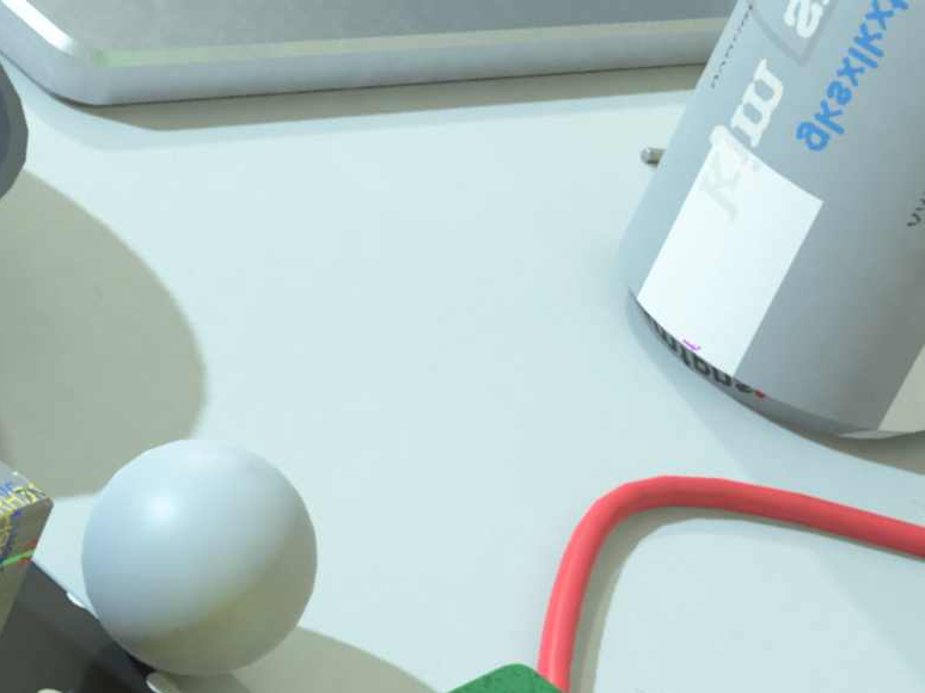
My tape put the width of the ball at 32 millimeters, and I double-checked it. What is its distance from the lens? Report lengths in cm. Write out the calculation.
Physical size ≈ 3.2 cm, as given
Edges: (84, 540), (316, 574)
Size in pixels = √((316 - 84)² + (574 - 540)²) = 234 px
Focal length ≈ 3670 px
Depth = focal length × physical size / size in pixels = 3670 × 3.2 / 234 = 50.2 cm
